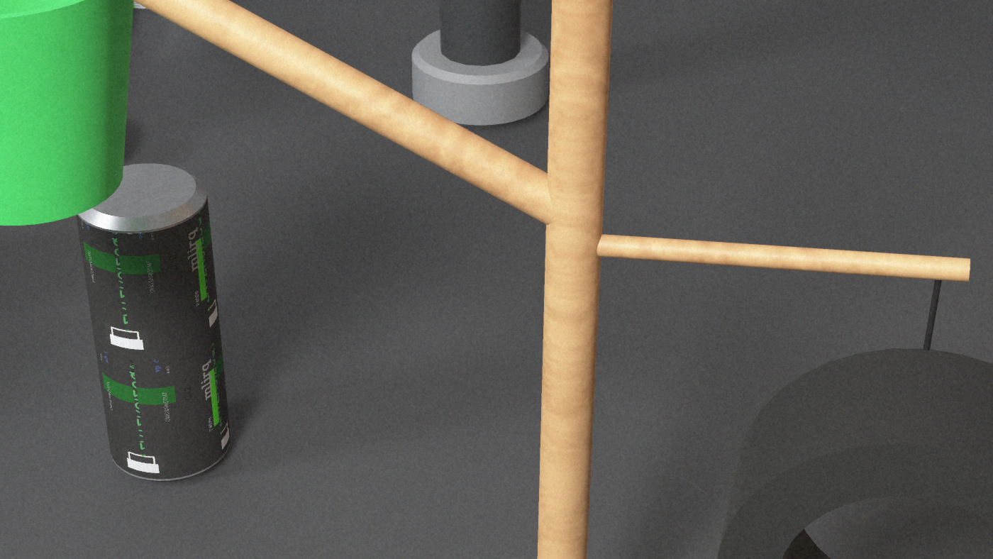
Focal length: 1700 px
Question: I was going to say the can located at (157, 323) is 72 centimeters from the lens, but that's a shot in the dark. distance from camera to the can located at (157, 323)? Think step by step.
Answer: Actual span ~ 5.2 cm
Opposite edges: (92, 329), (218, 316)
Apparent span = sqrt((218 - 92)**2 + (329 - 316)**2) = 127 px
Depth = focal length * actual span / apparent span = 1700 * 5.2 / 127 = 69.6 cm
